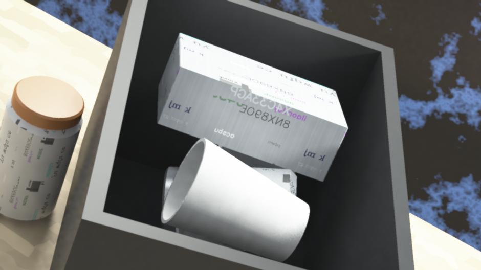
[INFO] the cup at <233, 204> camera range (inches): 39.4
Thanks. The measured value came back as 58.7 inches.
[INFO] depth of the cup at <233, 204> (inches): 58.7
